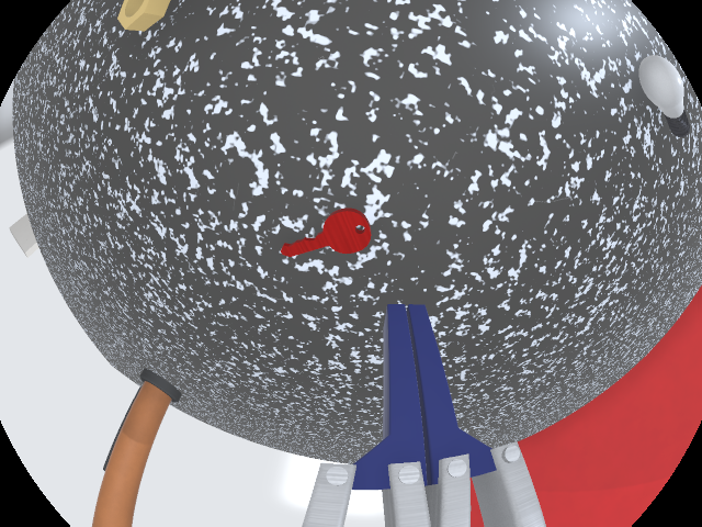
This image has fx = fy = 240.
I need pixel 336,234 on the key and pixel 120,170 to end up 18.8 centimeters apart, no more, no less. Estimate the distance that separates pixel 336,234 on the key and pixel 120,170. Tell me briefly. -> Estimated: 14.1 centimeters.
